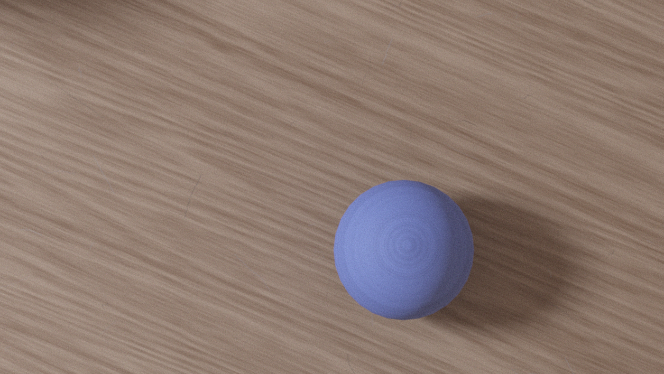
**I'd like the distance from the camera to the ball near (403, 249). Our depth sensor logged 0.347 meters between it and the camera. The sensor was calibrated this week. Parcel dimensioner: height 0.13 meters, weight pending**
0.347 meters

